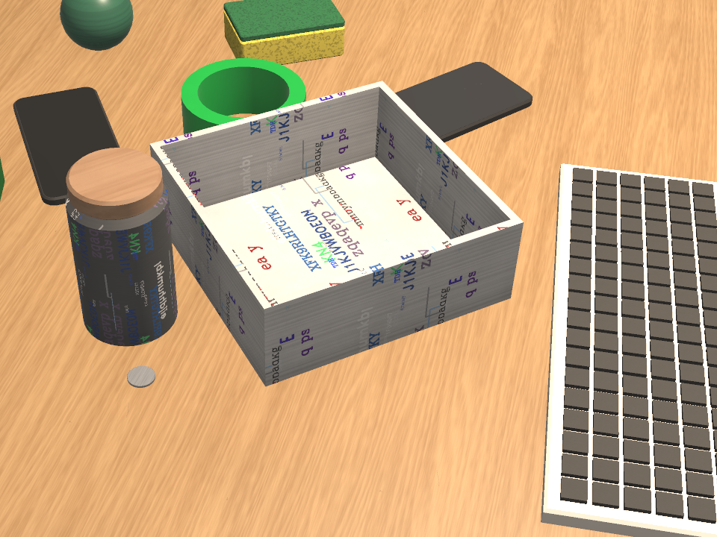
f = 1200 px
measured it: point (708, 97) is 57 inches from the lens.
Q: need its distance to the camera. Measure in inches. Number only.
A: 57
